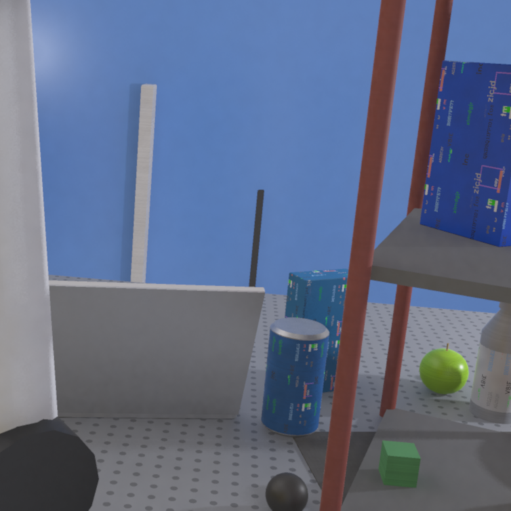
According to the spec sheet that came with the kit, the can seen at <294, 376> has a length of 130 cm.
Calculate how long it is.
That 130 cm doesn't fit this picture. I'd estimate 133 mm.

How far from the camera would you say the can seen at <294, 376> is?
885 mm

